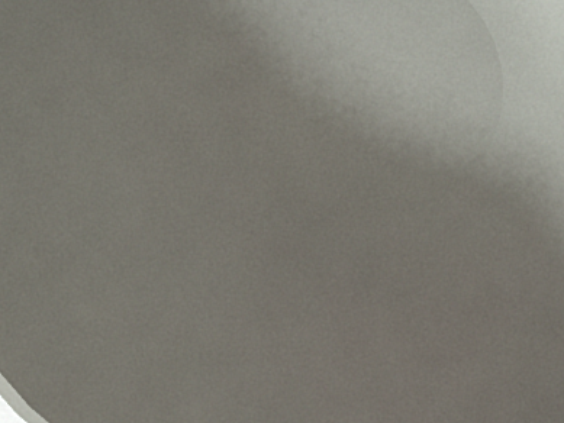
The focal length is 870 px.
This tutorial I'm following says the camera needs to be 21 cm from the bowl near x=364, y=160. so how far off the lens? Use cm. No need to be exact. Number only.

19

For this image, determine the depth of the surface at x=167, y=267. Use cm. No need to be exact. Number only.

19

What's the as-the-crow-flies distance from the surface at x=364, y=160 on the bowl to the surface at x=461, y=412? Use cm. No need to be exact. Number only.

6

